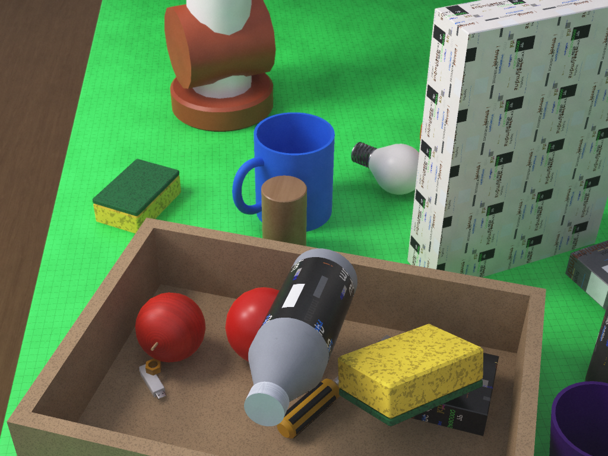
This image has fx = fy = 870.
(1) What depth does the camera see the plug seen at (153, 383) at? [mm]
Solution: About 760 mm from the camera.
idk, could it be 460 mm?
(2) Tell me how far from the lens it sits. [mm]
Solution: Its depth is about 760 mm.
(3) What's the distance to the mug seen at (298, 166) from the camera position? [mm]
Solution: The camera is 893 mm from the mug seen at (298, 166).
